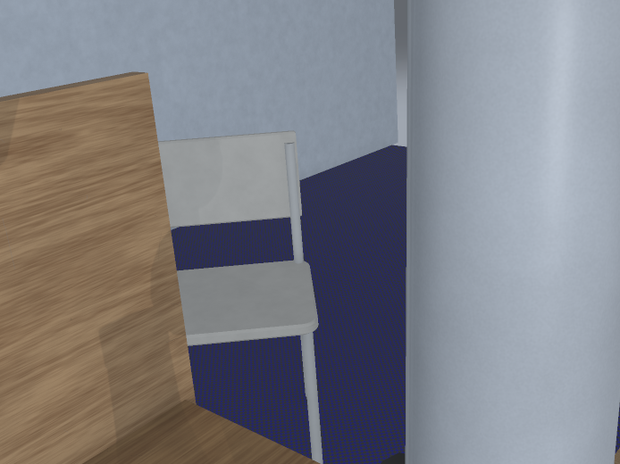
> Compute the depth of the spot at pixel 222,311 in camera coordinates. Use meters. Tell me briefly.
I'd say 1.9 m.
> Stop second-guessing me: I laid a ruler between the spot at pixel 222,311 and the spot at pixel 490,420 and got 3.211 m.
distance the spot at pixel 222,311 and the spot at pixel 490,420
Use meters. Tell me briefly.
That's given as 3.211 m.
